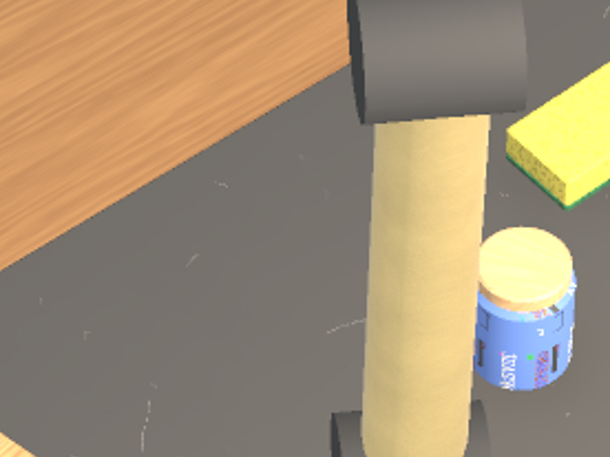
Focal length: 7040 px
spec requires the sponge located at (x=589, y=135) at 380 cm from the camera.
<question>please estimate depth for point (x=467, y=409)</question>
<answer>~467 cm</answer>
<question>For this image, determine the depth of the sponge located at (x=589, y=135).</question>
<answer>~513 cm</answer>
